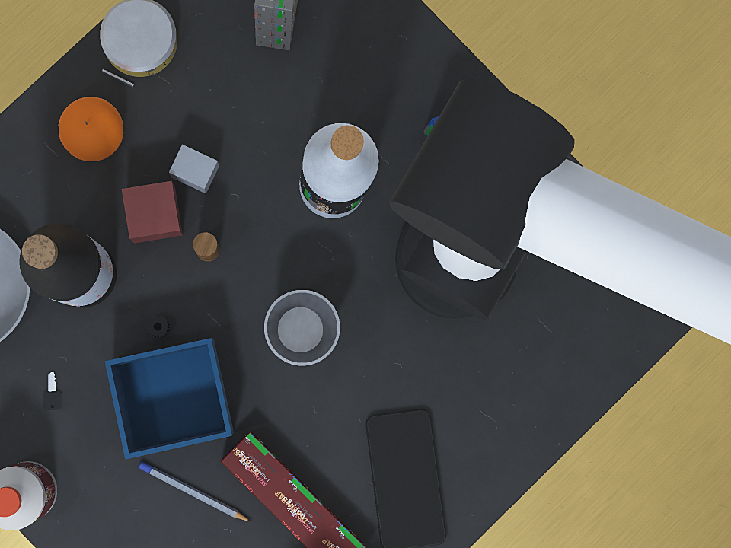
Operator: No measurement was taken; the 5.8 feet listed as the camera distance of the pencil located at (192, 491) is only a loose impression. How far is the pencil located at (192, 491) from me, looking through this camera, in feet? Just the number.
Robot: 5
